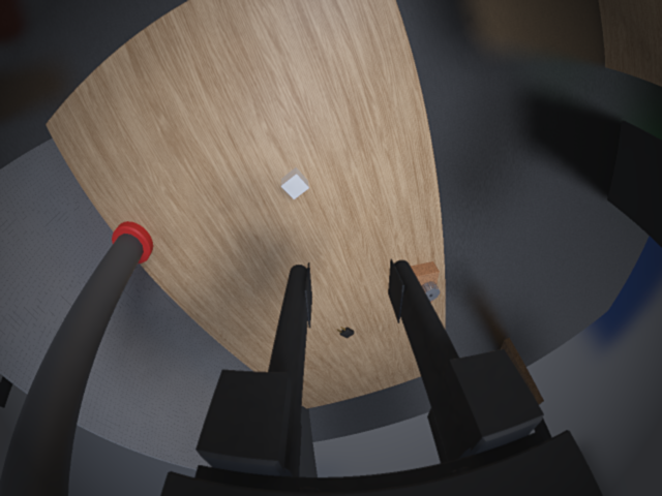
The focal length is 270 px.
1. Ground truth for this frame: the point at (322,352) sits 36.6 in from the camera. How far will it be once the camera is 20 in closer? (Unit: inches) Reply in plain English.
That would be 16.6 in.
